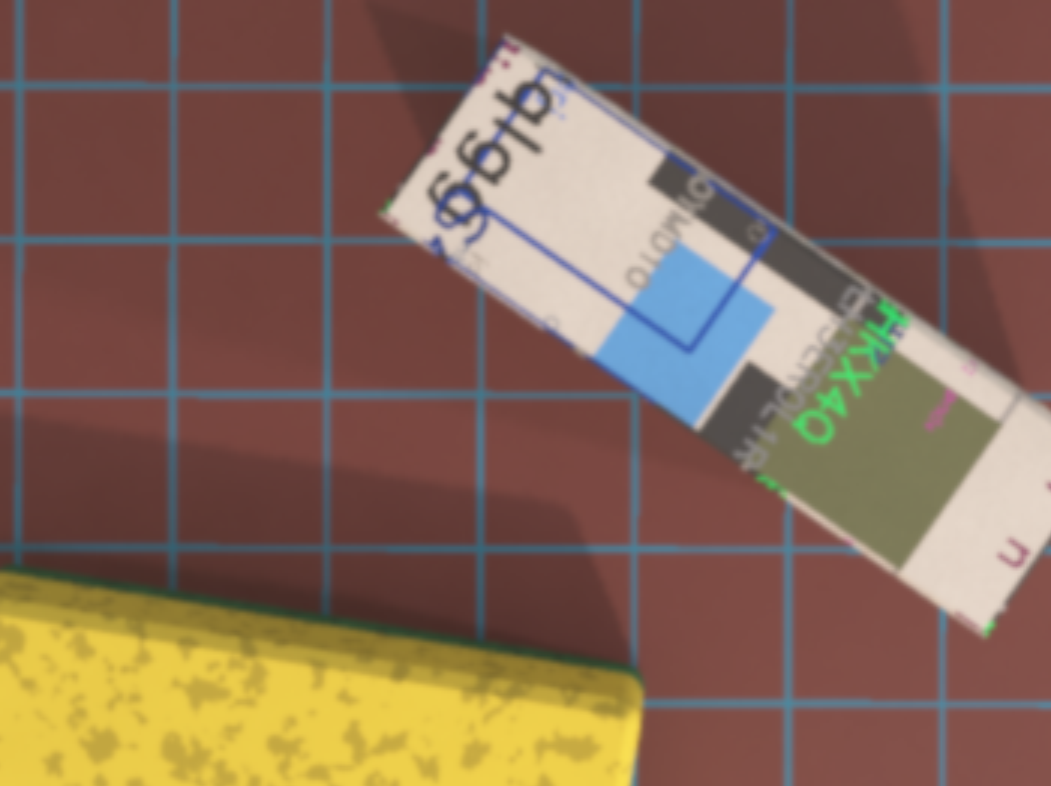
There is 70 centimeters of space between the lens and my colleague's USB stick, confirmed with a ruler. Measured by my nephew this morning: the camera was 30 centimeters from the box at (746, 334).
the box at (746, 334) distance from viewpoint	30 centimeters
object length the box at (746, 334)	10 centimeters
